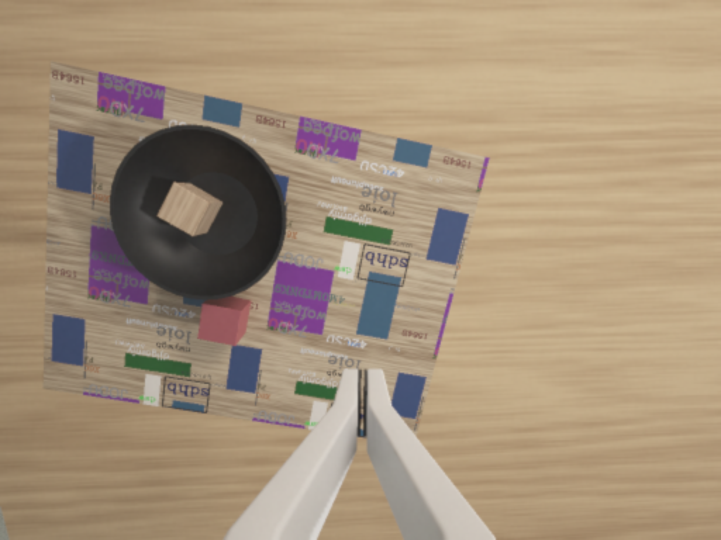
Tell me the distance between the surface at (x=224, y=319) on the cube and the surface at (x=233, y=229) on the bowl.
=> 72 mm
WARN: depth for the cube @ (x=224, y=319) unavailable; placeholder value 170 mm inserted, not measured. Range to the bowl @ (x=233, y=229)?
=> 282 mm
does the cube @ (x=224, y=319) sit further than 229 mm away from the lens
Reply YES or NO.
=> YES
